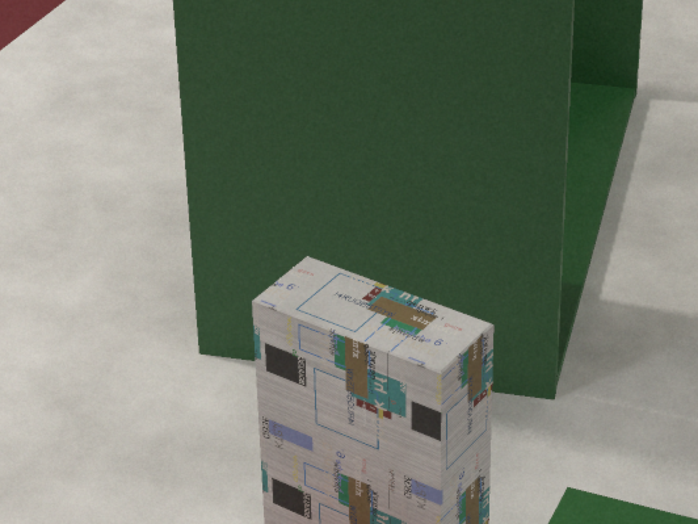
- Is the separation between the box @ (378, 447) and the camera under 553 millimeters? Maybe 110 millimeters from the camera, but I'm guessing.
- No.
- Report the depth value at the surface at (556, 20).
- 939 millimeters.
